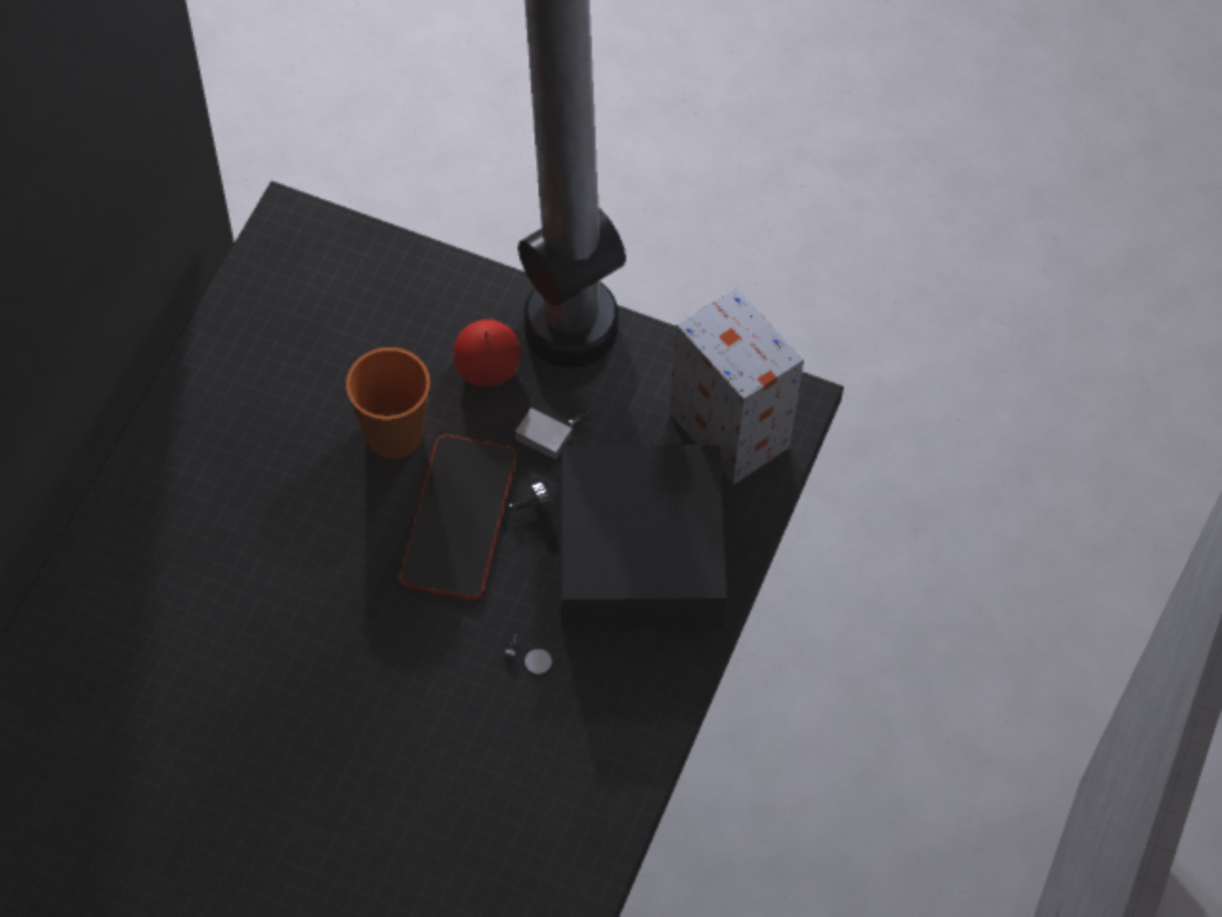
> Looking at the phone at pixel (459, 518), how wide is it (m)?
0.08 meters
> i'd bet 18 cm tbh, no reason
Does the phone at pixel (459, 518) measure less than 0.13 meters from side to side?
yes
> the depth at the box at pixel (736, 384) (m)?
2.16 meters
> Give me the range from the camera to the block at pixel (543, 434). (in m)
2.29 meters
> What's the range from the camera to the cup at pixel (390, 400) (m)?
2.3 meters
